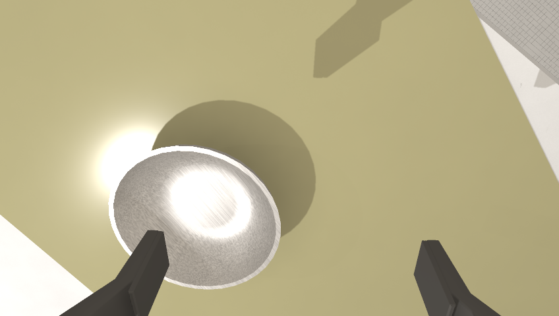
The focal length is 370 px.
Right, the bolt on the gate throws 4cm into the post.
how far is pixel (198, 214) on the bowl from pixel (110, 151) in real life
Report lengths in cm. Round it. 7cm
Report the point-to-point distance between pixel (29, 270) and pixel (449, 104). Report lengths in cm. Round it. 33cm
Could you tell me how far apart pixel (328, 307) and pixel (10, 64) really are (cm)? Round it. 27cm
